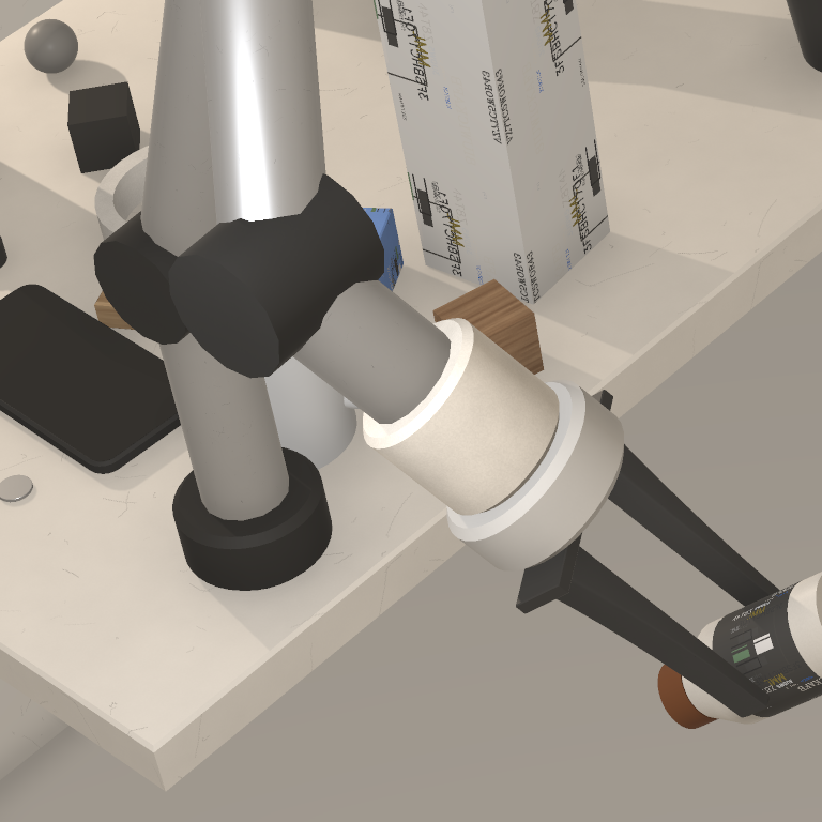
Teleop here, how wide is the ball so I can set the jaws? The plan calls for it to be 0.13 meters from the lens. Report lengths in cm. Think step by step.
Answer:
Distance from the camera ≈ 183.2 cm
Edge pixels: (24, 46), (77, 46)
Apparent size = 77 - 24 = 53 px
Focal length ≈ 3130 px
Actual size = distance from the camera × apparent size / focal length = 183.2 × 53 / 3130 = 3.1 cm
